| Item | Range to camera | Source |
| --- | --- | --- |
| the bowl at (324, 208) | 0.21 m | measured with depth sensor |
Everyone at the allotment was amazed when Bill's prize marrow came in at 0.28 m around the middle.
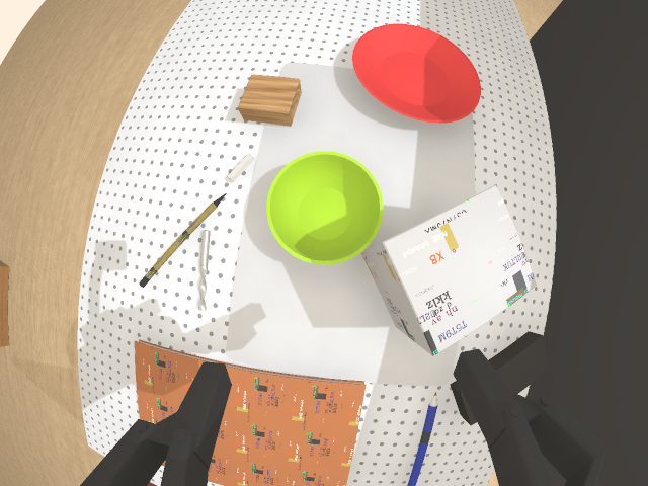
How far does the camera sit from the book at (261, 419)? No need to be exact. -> 0.19 m
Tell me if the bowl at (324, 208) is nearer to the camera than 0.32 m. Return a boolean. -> True
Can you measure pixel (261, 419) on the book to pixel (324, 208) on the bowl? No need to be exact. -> 0.18 m
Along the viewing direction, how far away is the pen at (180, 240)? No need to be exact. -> 0.21 m
